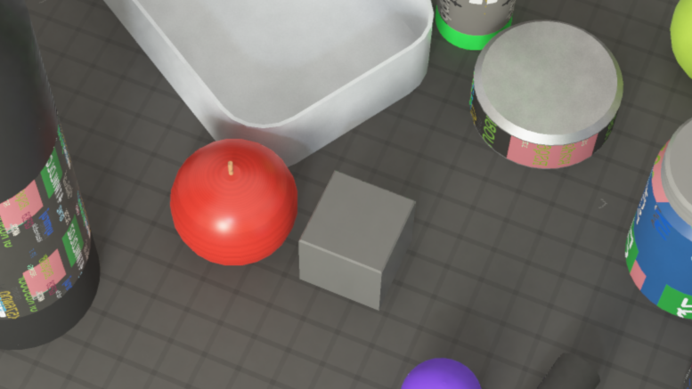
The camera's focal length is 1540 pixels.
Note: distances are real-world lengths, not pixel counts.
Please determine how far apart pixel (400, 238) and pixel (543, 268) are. 9.1 cm
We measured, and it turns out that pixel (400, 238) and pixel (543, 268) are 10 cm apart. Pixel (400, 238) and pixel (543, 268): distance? Based on your figure, 10 cm.
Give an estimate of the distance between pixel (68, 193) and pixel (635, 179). It comes to 36.2 cm.
